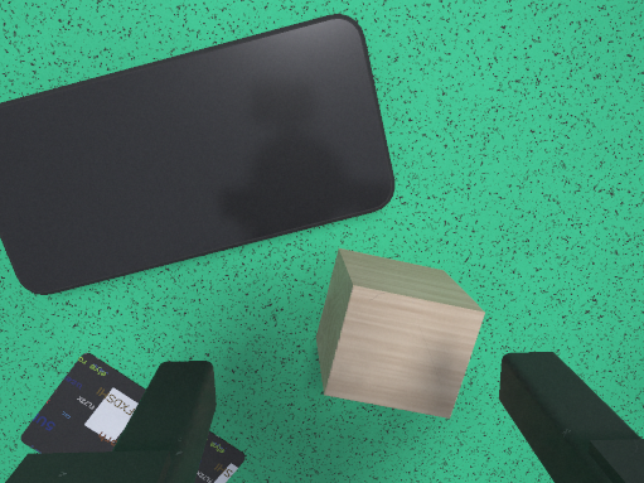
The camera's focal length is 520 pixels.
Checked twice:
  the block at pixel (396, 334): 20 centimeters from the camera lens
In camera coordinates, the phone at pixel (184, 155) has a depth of 22 centimeters.
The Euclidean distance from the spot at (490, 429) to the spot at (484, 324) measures 6 centimeters.
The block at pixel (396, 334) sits 20 centimeters from the camera.
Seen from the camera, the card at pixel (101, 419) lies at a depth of 26 centimeters.
